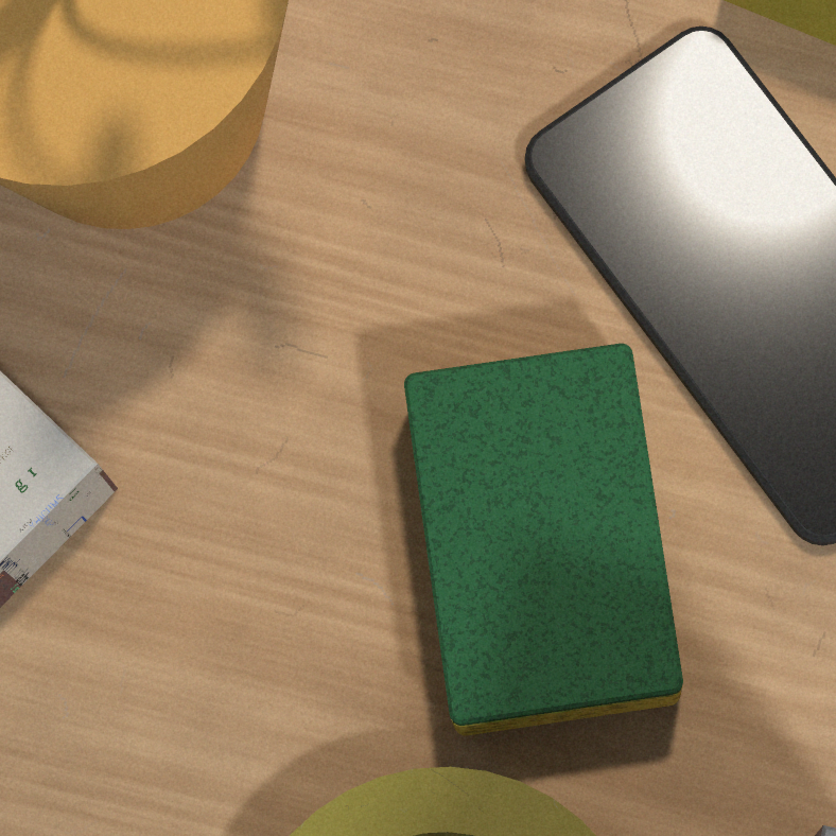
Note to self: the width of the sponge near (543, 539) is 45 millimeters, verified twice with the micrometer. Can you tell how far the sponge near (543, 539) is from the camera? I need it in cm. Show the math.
Real size ≈ 4.5 cm (your figure)
Edge pixels: (427, 556), (658, 522)
Size in pixels = √((658 − 427)² + (556 − 522)²) = 233 px
Focal length ≈ 3140 px
Distance from the camera = focal length × real size / size in pixels = 3140 × 4.5 / 233 = 60.6 cm
